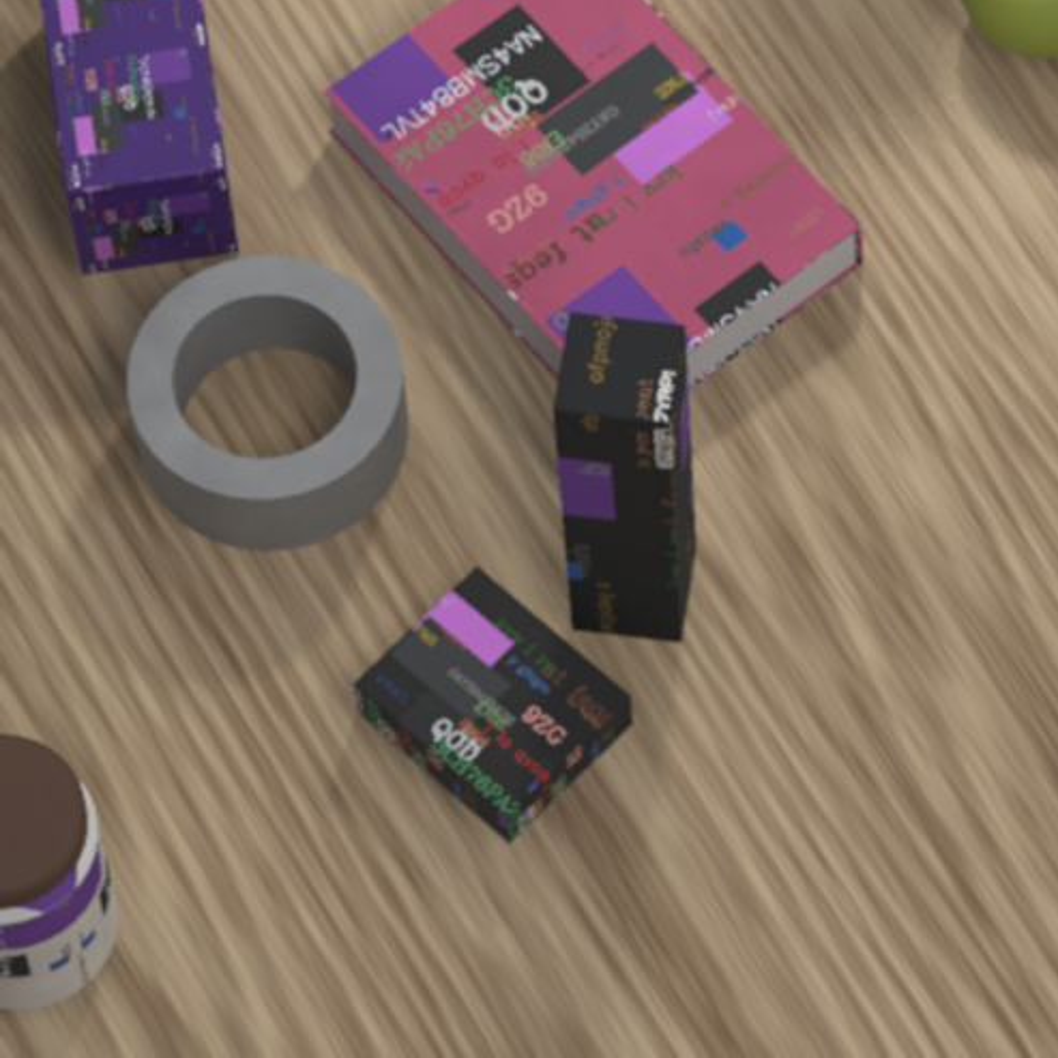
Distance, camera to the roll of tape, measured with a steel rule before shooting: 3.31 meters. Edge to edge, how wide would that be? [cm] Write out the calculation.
Depth = 331.0 cm (from the question)
Endpoints: (137, 429), (402, 376)
Size in pixels = sqrt((402 - 137)^2 + (429 - 376)^2) = 270 px
Focal length: about 7390 px
Actual size = depth * size in pixels / focal length = 331.0 * 270 / 7390 = 12.1 cm
